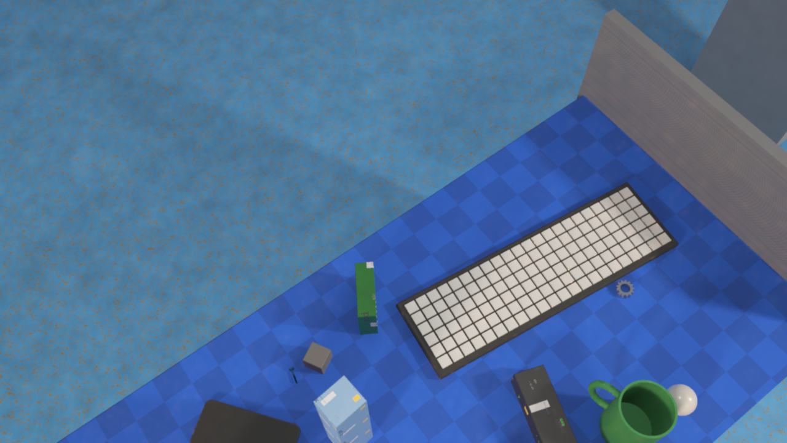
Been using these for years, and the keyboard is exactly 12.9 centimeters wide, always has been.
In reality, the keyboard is 12.9 centimeters wide.
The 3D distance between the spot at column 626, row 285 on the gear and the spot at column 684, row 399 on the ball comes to 19.2 centimeters.
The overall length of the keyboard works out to 43.1 centimeters.
